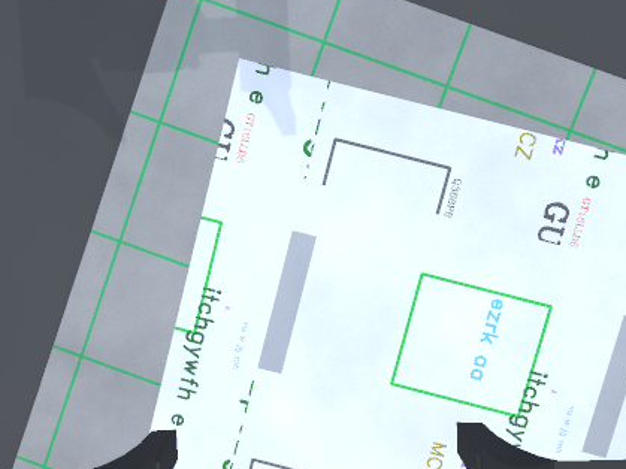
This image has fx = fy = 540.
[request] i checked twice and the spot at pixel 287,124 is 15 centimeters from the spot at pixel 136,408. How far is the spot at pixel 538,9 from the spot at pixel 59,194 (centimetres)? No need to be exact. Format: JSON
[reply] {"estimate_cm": 23}
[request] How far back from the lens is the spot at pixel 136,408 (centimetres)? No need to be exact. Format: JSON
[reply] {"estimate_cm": 25}
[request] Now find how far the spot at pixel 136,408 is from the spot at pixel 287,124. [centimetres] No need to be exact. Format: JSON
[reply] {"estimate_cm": 15}
